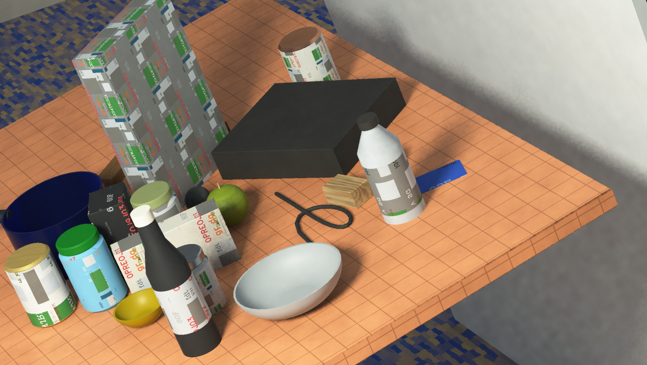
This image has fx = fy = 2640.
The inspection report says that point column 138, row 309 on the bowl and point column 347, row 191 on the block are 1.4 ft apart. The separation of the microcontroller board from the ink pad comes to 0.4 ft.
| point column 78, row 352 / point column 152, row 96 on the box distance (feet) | 1.8 |
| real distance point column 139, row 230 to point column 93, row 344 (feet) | 1.1 |
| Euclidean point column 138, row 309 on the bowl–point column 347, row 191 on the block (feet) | 1.4 |
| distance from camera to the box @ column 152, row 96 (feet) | 16.1 |
